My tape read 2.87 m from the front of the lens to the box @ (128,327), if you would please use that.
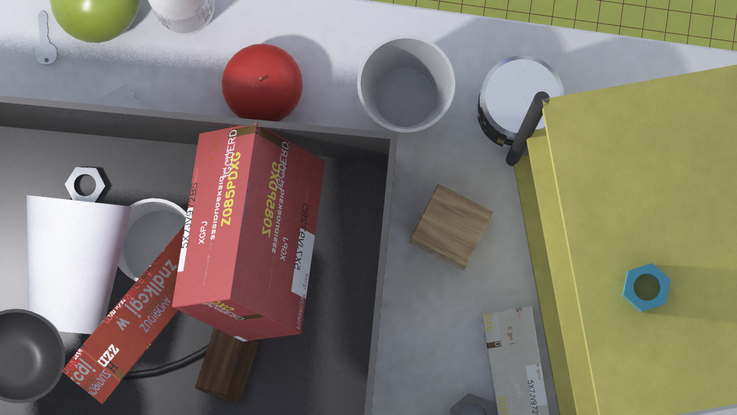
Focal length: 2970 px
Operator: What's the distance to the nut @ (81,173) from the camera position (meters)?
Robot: 3.13 m
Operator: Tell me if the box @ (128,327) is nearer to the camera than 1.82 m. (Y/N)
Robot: N
